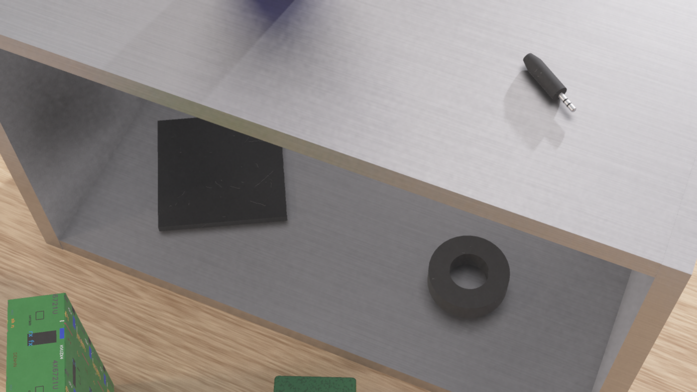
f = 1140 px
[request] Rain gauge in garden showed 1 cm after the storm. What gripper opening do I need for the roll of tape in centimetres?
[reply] 6.5 centimeters
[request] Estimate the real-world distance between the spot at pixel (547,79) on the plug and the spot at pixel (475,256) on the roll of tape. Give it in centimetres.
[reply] 29.2 centimeters
